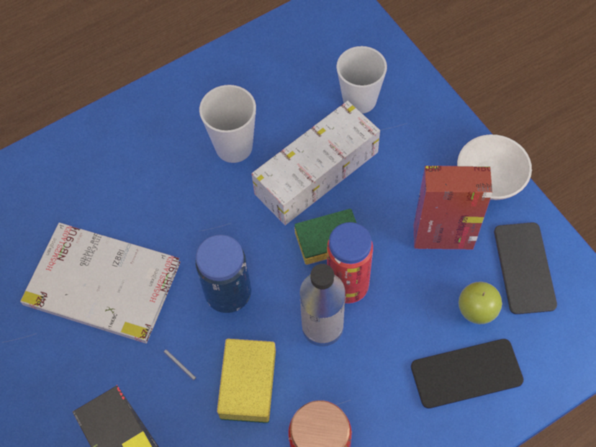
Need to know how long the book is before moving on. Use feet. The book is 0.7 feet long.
0.7
